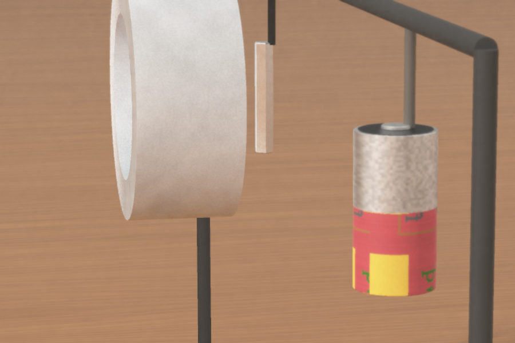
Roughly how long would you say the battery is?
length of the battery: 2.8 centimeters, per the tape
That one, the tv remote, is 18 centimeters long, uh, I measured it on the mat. 2.8 centimeters
